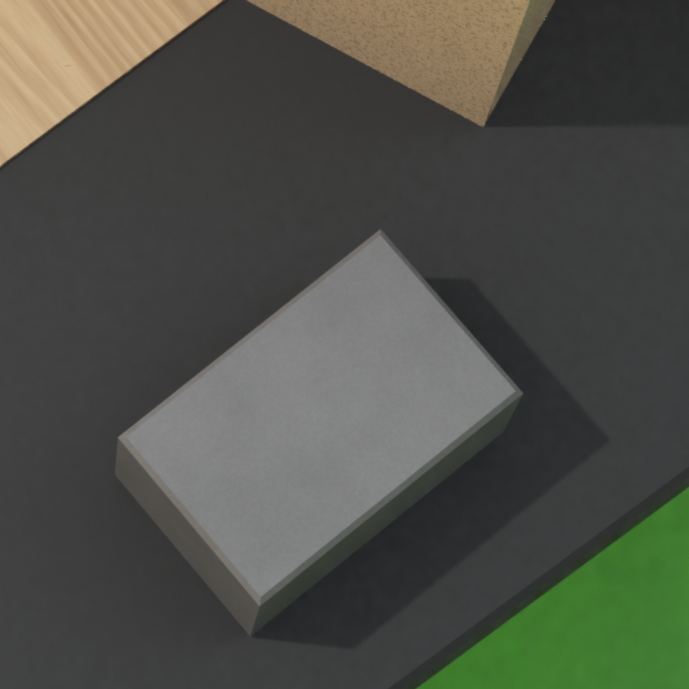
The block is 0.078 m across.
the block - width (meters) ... 0.078
